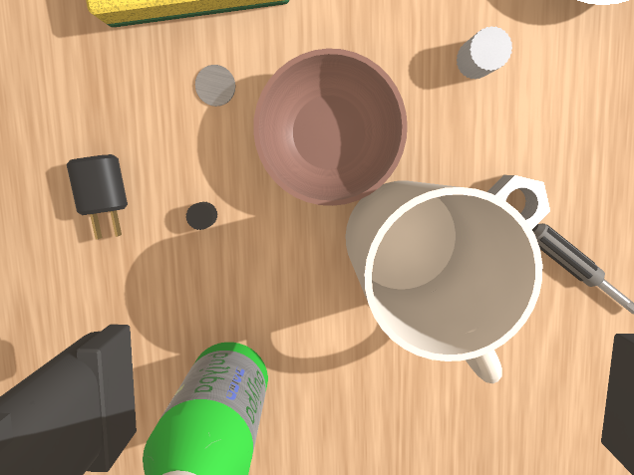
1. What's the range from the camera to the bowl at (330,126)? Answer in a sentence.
The camera sees the bowl at (330,126) at a depth of 28.9 cm.
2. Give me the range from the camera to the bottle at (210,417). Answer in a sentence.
The distance between the lens and the bottle at (210,417) is 22.1 cm.
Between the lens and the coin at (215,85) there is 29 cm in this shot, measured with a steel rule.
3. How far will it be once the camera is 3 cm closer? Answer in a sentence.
That would be 26 cm.
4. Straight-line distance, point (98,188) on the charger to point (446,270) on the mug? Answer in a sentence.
The Euclidean distance from point (98,188) on the charger to point (446,270) on the mug measures 22.3 cm.
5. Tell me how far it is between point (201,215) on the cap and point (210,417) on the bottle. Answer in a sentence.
The Euclidean distance from point (201,215) on the cap to point (210,417) on the bottle measures 12.2 cm.
